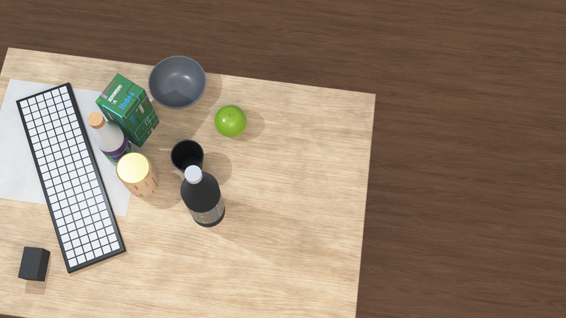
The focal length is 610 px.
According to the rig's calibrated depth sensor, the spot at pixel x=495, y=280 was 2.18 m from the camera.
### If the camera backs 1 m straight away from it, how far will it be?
3.18 m

